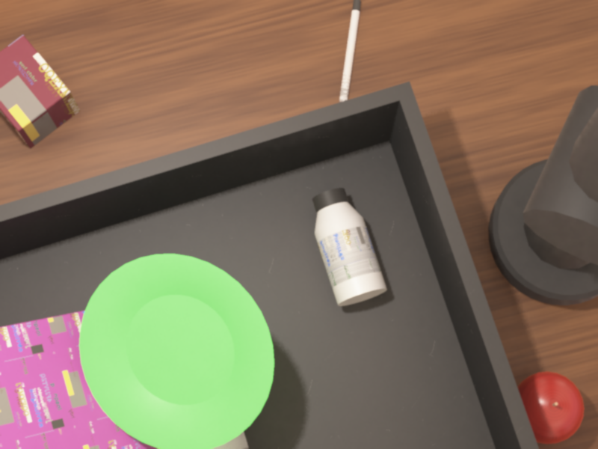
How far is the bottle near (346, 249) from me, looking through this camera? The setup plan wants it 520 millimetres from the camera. 1118 millimetres
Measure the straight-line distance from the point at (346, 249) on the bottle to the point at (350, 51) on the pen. 197 millimetres
